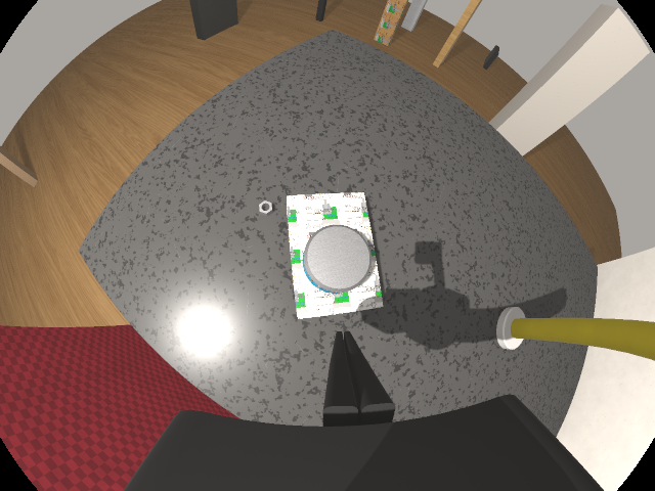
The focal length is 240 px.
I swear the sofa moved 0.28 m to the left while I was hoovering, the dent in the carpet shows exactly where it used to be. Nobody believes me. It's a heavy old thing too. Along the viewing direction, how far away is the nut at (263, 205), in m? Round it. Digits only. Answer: 0.35
